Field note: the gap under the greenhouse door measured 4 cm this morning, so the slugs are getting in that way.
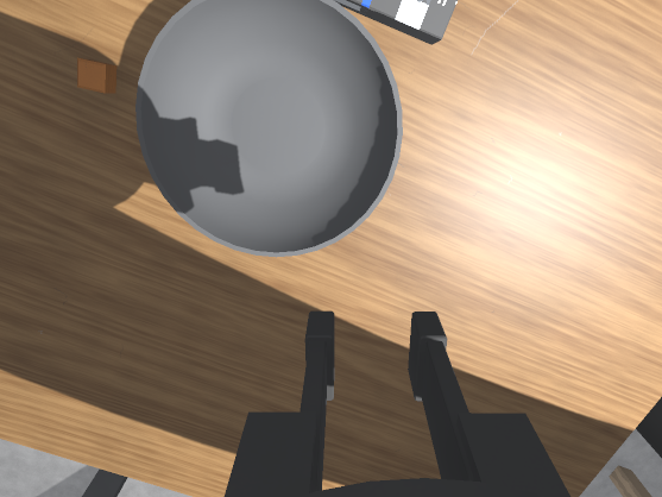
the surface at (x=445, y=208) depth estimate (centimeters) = 30.3
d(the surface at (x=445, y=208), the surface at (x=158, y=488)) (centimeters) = 176.6
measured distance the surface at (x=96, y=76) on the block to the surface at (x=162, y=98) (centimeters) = 4.3
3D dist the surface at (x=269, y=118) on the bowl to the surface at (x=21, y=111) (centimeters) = 15.7
